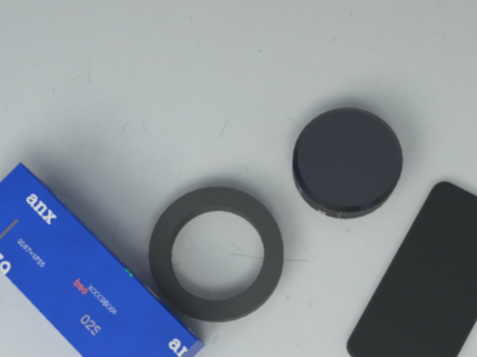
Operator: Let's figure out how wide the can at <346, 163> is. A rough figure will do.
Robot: About 8 centimetres.
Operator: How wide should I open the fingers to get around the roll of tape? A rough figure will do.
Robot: About 11 centimetres.
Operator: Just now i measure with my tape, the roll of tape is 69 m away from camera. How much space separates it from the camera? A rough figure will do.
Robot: I think there's been a mix-up: it looks like 69 centimetres, not 69 m.
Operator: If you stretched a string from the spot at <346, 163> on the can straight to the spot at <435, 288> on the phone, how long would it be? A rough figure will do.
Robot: About 12 centimetres.
